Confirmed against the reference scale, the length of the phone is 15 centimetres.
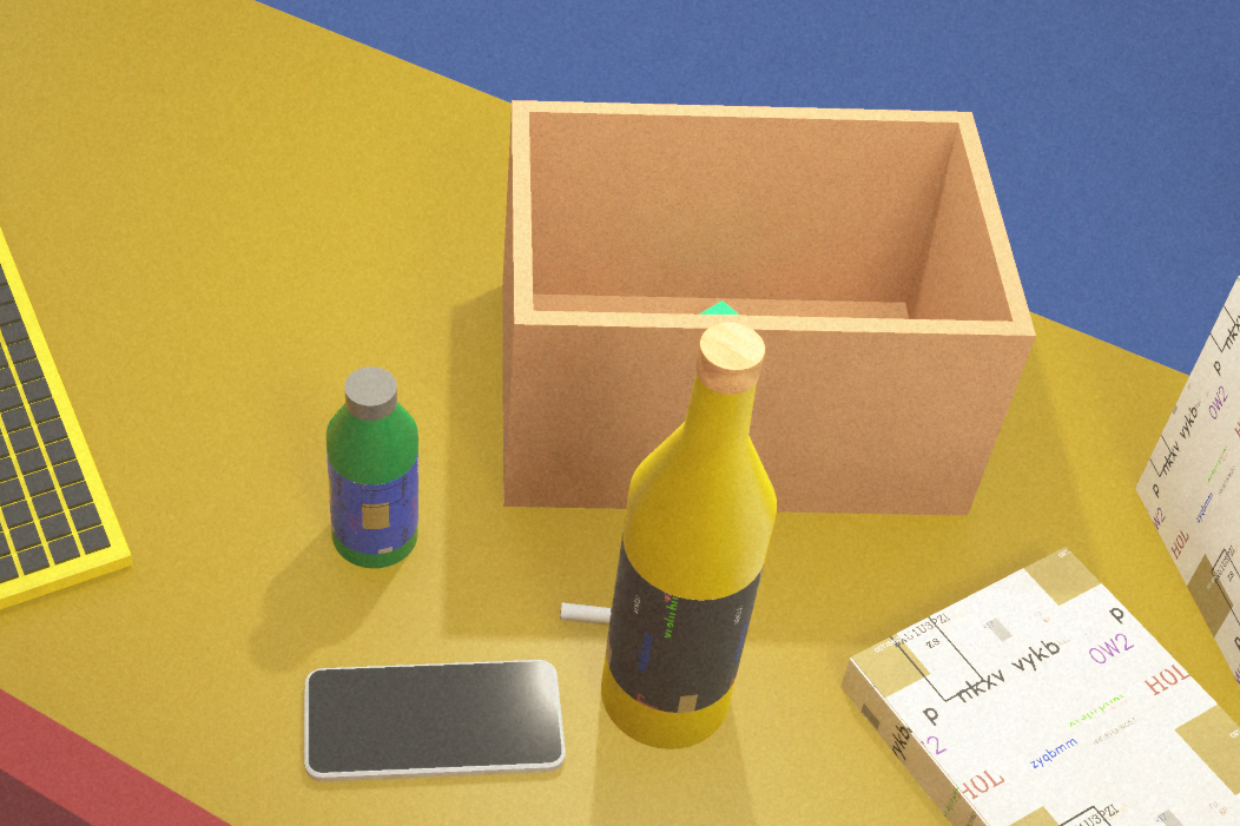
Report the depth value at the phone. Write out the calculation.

True span = 15.0 cm (given)
Edge pixels: (305, 725), (560, 714)
Apparent span = √((560 − 305)² + (725 − 714)²) = 255 px
Focal length ≈ 1760 px
Distance = focal length × true span ÷ apparent span = 1760 × 15.0 ÷ 255 = 103.5 cm
